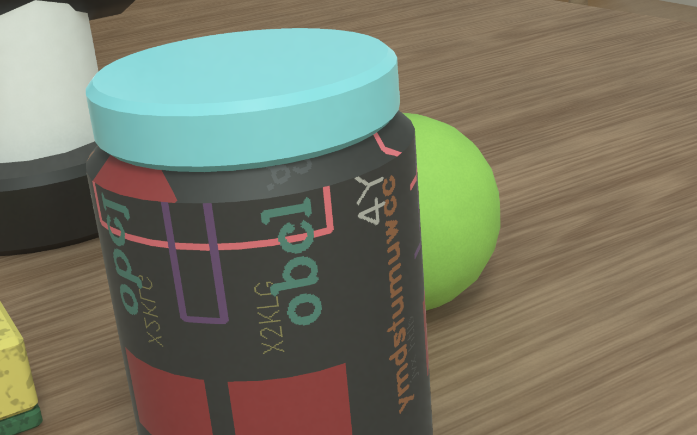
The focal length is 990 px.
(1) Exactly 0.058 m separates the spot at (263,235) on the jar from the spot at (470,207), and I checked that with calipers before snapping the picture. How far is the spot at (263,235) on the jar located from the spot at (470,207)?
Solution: 0.058 m
